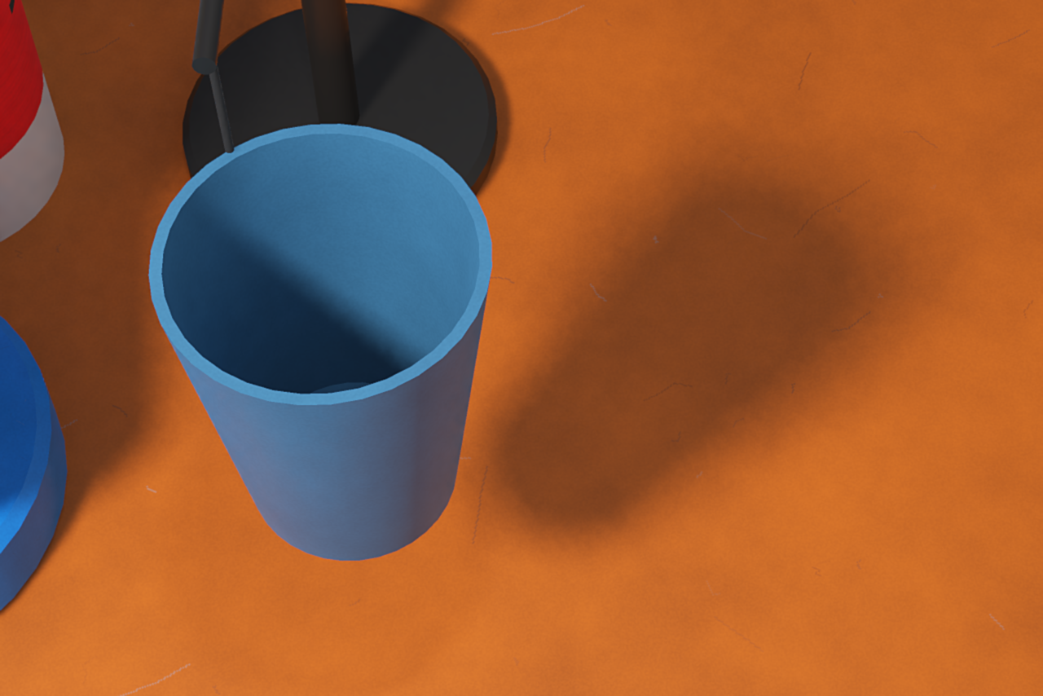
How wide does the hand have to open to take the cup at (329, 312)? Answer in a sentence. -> Edge to edge, the cup at (329, 312) spans 3.1 in.
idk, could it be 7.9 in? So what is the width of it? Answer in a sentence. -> The span of the cup at (329, 312) from edge to edge is 3.1 in.
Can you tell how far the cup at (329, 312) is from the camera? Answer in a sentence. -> Seen from the camera, the cup at (329, 312) lies at a depth of 23.5 in.
